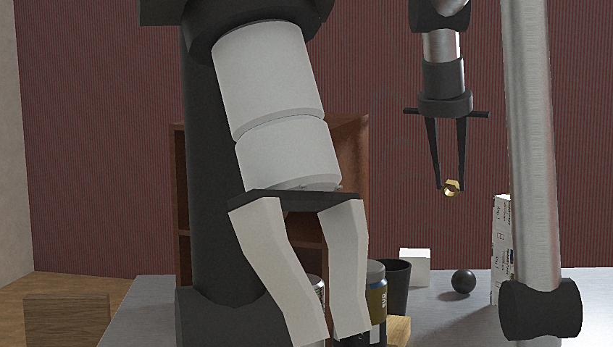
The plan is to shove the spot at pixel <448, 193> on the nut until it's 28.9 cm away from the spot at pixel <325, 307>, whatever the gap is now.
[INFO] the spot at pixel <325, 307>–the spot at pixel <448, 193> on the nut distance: 30.6 cm
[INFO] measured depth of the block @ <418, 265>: 141.4 cm
